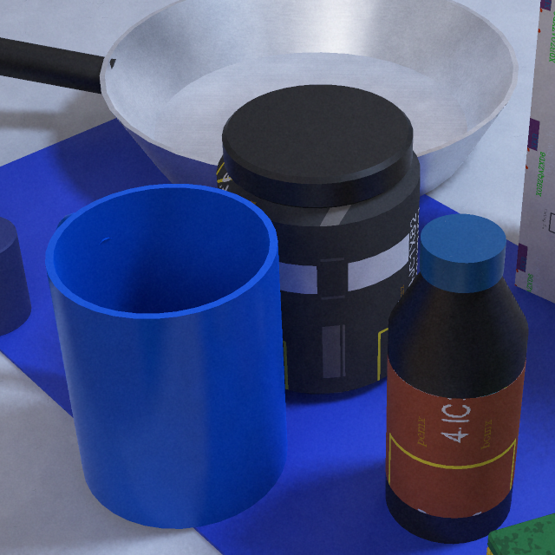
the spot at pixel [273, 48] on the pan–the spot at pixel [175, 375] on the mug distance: 41.2 cm
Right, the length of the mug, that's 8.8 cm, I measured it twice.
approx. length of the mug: 8.8 cm
